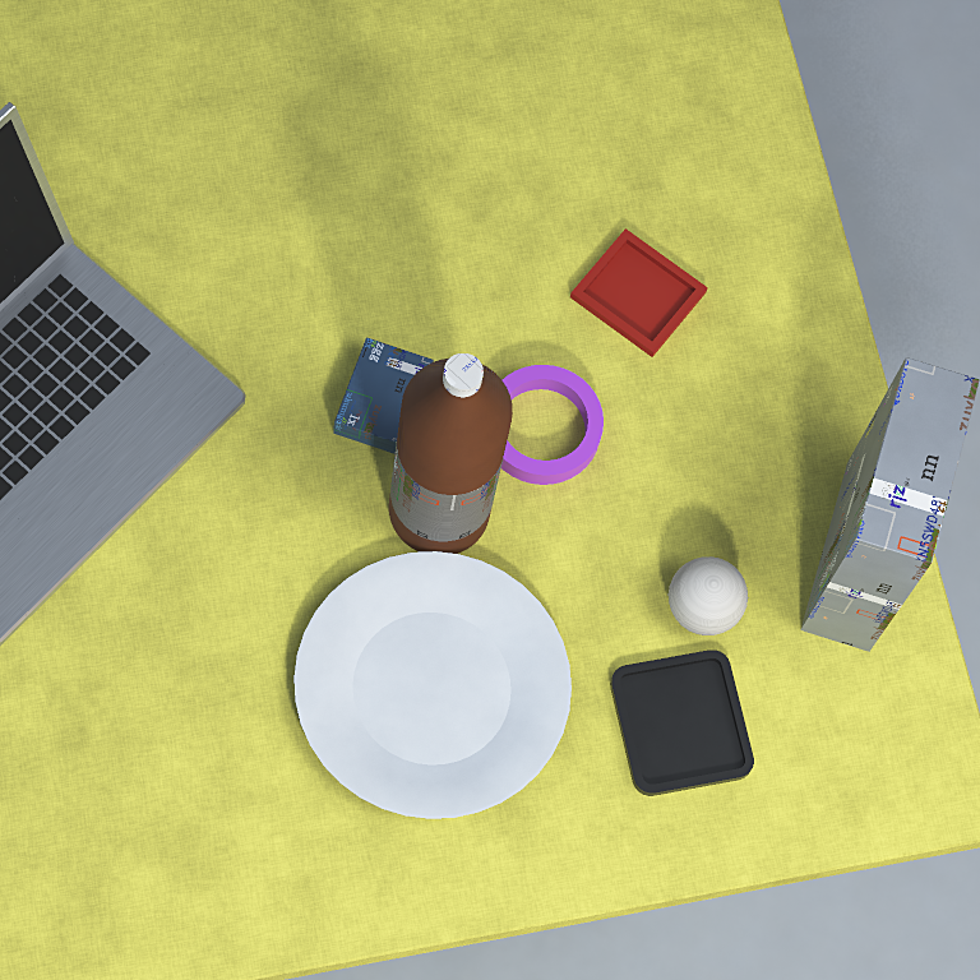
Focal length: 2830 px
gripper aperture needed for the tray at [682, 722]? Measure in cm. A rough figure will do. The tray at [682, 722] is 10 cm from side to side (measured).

10 cm

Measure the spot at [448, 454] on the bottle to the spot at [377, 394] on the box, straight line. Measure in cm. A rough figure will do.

around 24 cm

